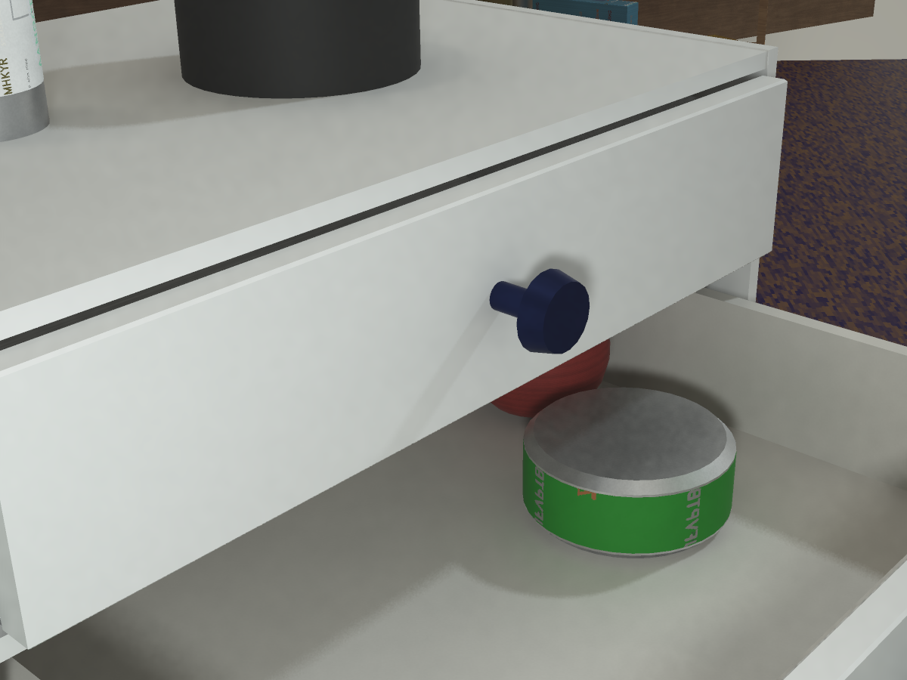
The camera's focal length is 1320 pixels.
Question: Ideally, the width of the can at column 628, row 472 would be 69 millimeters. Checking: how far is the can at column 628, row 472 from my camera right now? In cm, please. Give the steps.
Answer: True span ≈ 8.2 cm
Endpoints: (523, 471), (734, 474)
Apparent span = √((734 - 523)² + (474 - 471)²) = 211 px
Distance from the camera = focal length × true span / apparent span = 1320 × 8.2 / 211 = 51.3 cm
